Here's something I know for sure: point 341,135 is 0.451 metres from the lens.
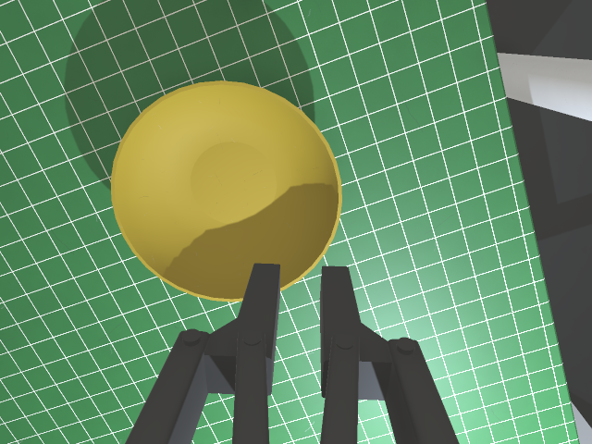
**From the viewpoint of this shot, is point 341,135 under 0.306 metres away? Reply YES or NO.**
NO.

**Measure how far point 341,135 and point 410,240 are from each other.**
0.123 metres.

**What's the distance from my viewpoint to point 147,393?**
0.55 metres.

